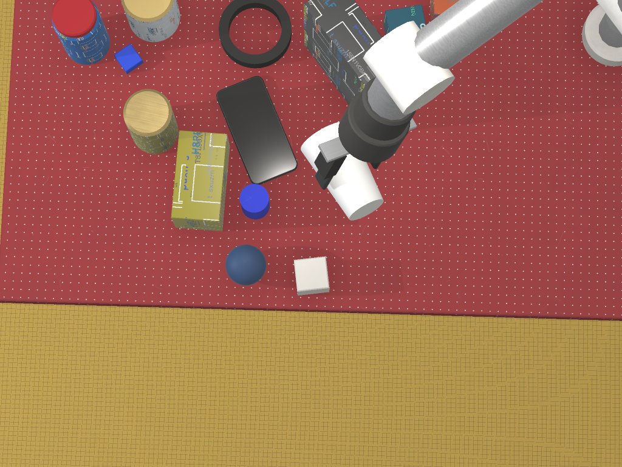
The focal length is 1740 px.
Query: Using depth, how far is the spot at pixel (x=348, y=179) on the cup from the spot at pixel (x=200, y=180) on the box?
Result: ~37 centimetres
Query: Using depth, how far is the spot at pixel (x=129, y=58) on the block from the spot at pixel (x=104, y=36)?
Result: ~6 centimetres
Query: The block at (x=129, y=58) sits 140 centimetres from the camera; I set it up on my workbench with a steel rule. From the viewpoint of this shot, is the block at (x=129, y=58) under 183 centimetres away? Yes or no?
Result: yes
